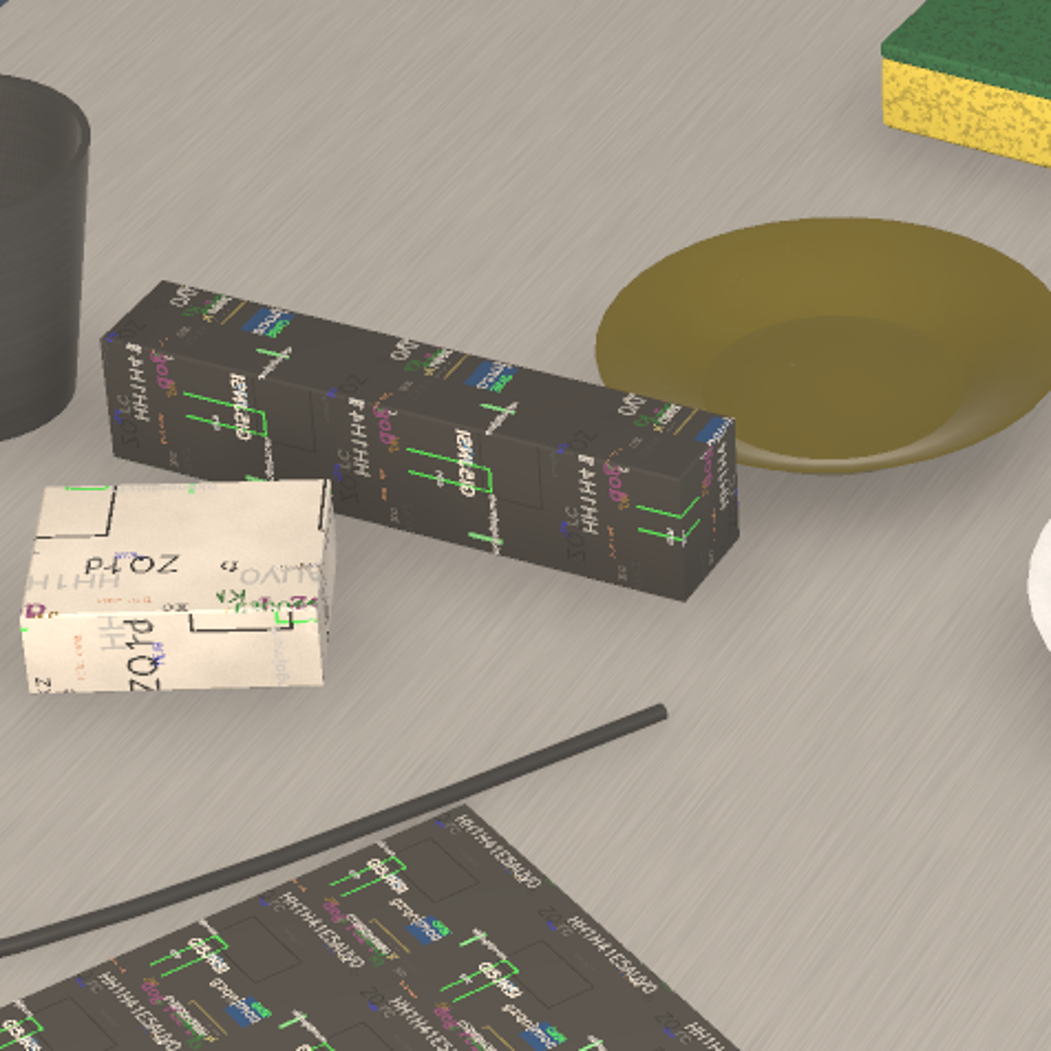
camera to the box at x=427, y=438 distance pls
Around 164 cm
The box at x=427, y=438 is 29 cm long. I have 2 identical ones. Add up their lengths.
58 cm
